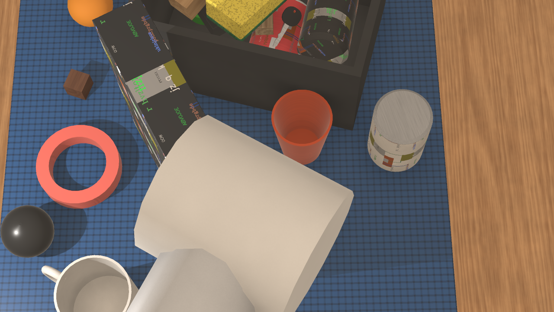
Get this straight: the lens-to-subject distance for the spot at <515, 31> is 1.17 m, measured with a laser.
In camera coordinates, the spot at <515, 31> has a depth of 1.17 m.
